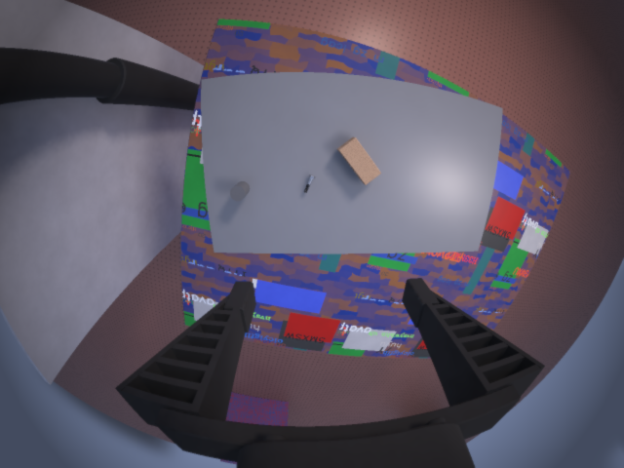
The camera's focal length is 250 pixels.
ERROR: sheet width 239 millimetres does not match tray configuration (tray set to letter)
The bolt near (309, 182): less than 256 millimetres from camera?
No
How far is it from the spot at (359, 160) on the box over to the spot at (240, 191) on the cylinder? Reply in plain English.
About 186 millimetres, straight-line.
